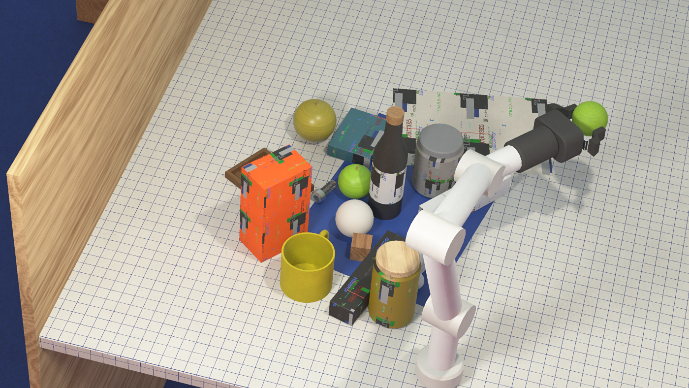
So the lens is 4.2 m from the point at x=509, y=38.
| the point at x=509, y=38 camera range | 4.2 m |
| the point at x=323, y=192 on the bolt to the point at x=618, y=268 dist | 0.7 m |
